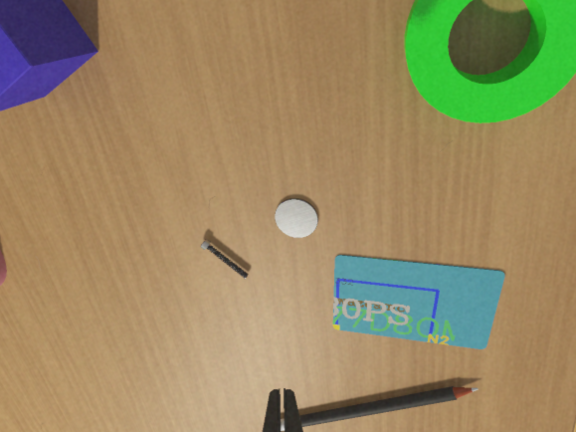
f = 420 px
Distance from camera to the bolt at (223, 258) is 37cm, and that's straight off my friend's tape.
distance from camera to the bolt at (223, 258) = 37cm
